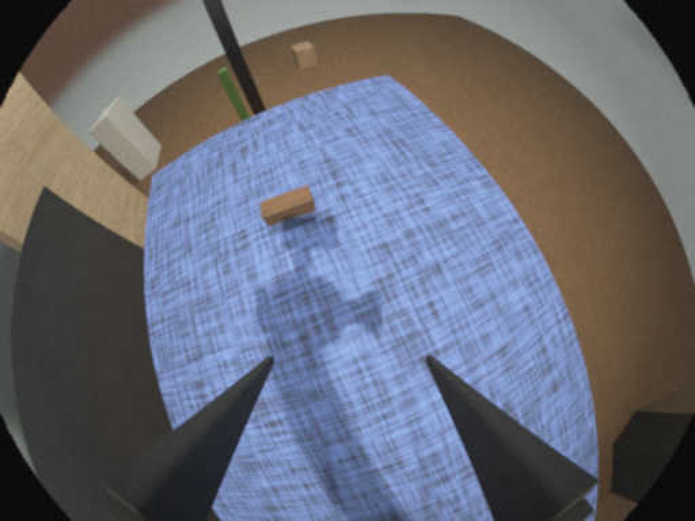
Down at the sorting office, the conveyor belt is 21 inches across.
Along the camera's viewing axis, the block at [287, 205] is 10.3 inches out.
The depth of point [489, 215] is 10.2 inches.
